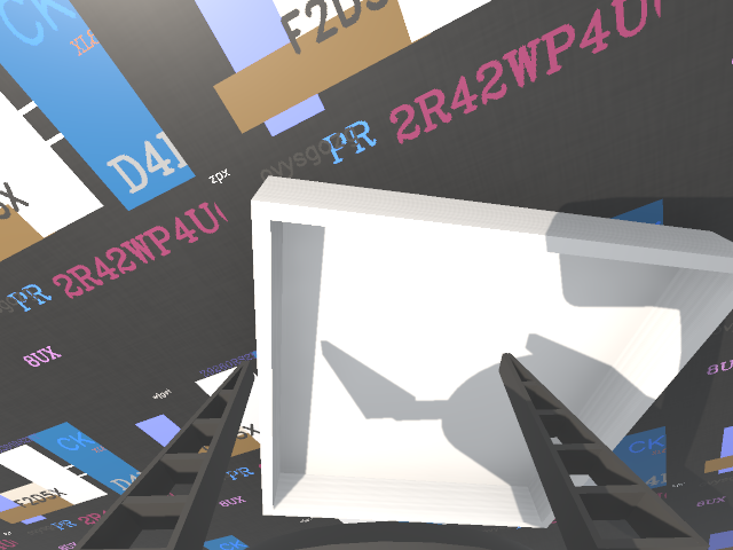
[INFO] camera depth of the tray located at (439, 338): 169 mm
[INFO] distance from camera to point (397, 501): 222 mm
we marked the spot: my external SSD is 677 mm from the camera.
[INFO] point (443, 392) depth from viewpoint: 189 mm
